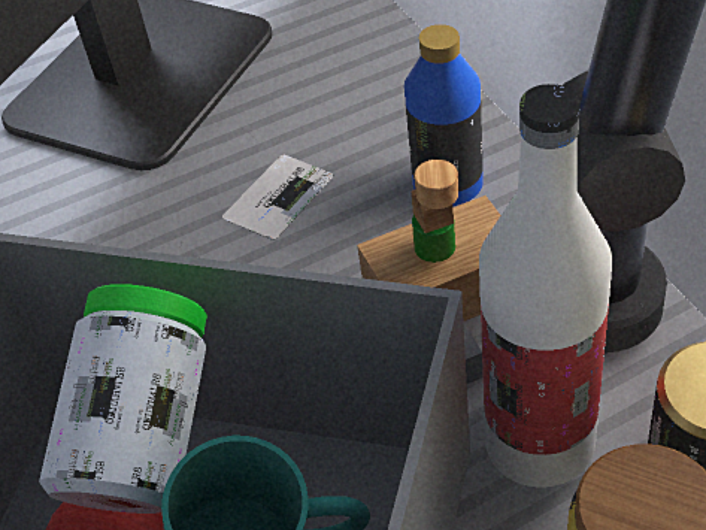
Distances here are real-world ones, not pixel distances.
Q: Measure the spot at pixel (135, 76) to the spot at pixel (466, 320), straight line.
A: Roughly 41.3 centimetres.
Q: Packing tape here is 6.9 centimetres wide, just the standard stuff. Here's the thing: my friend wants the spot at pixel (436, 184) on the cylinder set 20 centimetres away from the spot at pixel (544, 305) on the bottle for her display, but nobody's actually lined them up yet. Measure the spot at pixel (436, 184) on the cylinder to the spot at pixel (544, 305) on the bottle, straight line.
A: roughly 18.6 centimetres
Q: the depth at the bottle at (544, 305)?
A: It's 63.1 centimetres away.
